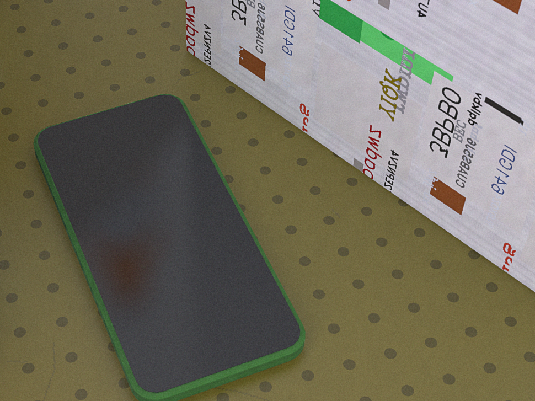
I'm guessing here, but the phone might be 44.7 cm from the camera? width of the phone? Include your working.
Distance ≈ 45.0 cm
Opposite edges: (85, 277), (243, 213)
Size in pixels = √((243 − 85)² + (277 − 213)²) = 170 px
Focal length ≈ 1150 px
Actual size = distance × size in pixels / focal length = 45.0 × 170 / 1150 = 6.7 cm
